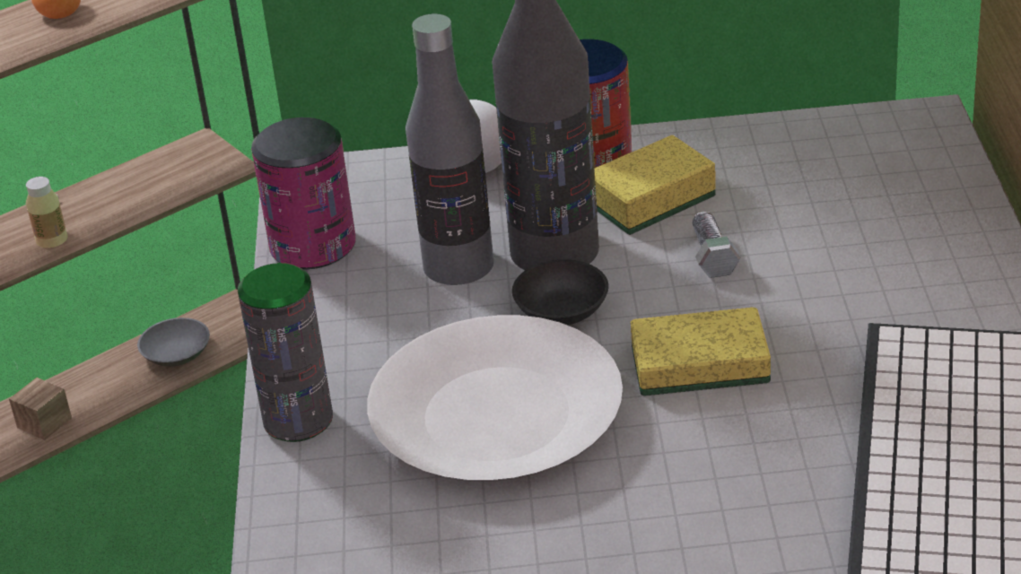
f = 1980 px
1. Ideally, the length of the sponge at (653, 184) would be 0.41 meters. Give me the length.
about 0.11 meters
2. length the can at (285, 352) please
about 0.14 meters
